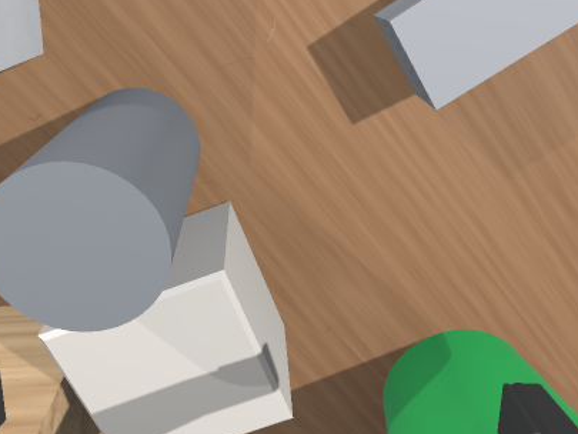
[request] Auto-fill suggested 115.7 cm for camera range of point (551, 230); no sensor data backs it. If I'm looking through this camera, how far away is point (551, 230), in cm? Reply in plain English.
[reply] 19.8 cm.
